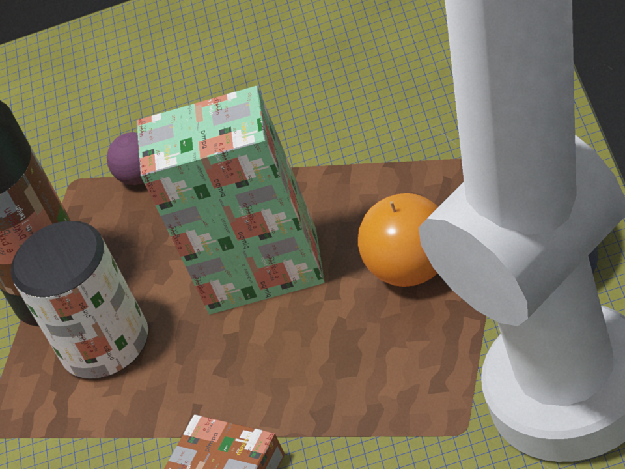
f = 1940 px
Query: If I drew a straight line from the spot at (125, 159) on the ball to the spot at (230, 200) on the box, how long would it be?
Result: I'd say 0.2 meters.
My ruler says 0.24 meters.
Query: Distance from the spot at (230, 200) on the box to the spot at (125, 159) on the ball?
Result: According to the information above, 0.24 meters.
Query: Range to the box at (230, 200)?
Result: Depth: 1.68 meters.
